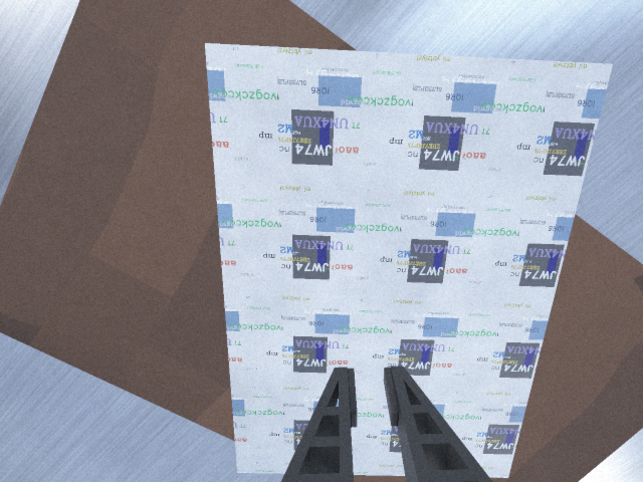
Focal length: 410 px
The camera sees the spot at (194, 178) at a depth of 23.6 centimeters.
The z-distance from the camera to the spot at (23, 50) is 21.9 centimeters.
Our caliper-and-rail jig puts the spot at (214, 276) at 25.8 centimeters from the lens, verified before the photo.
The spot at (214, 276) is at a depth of 25.8 centimeters.
